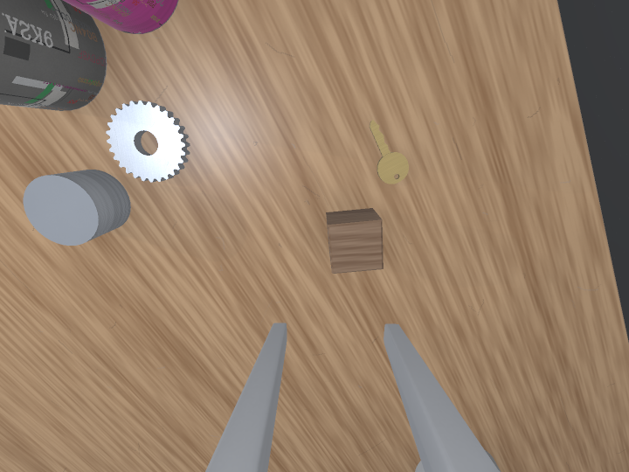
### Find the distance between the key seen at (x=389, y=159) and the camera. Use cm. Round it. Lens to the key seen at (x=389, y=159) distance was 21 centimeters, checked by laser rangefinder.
21

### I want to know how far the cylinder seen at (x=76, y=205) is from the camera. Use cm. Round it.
19

